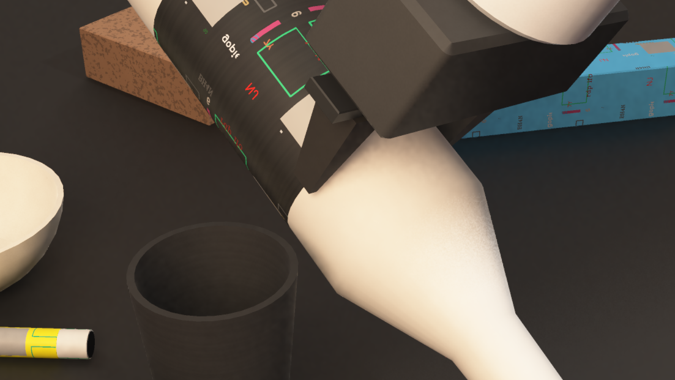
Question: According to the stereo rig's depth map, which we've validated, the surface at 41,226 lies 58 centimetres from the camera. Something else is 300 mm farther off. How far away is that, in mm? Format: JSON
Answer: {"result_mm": 880}

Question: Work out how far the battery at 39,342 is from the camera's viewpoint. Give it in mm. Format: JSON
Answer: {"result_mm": 551}

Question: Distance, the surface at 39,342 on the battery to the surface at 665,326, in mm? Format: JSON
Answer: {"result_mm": 309}

